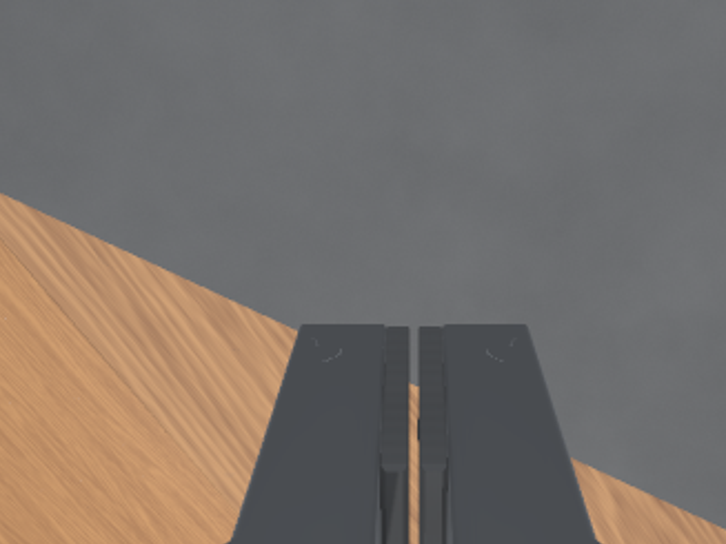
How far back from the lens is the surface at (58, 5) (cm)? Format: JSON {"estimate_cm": 30.9}
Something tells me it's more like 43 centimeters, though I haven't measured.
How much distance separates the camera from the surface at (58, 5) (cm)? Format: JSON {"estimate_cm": 30.9}
